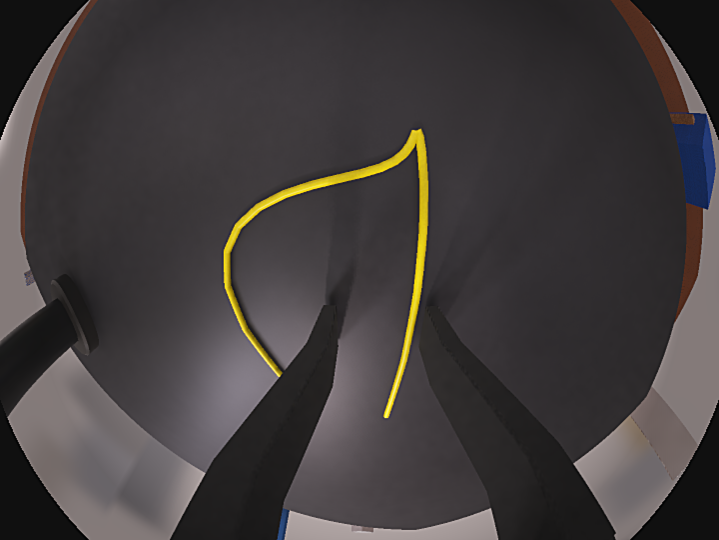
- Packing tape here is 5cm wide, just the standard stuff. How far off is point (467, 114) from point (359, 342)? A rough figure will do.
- about 11cm
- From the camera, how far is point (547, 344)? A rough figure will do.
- about 11cm
